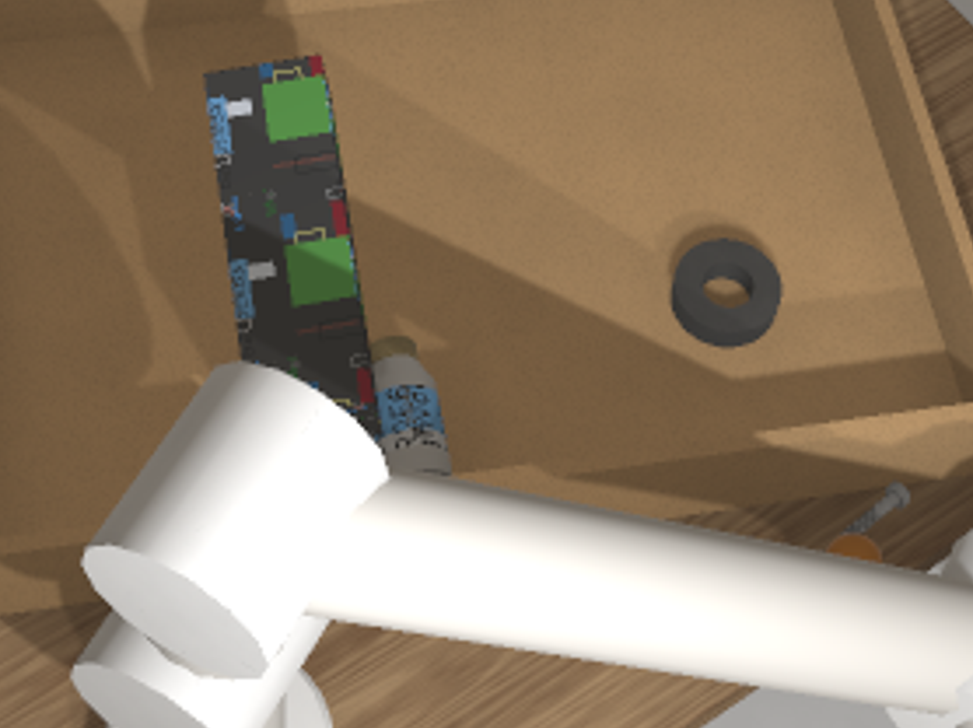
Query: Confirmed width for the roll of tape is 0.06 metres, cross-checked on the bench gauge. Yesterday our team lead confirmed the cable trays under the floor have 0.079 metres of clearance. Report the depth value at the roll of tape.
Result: about 1.36 metres
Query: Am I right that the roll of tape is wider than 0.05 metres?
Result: yes
